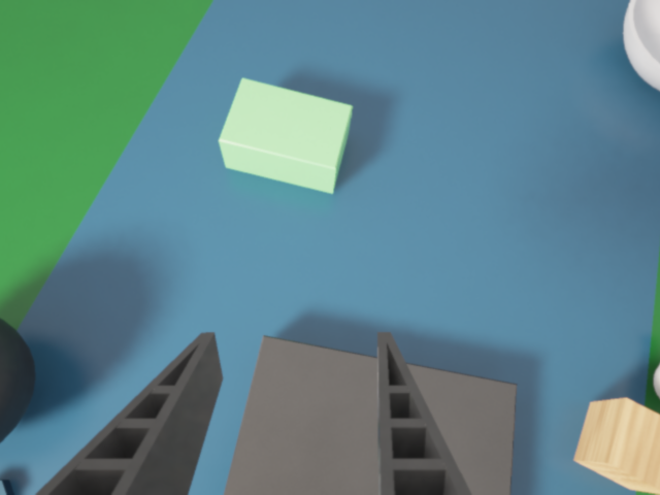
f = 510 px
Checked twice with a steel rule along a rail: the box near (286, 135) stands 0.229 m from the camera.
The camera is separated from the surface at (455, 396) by 0.2 m.
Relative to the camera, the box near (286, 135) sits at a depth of 0.229 m.
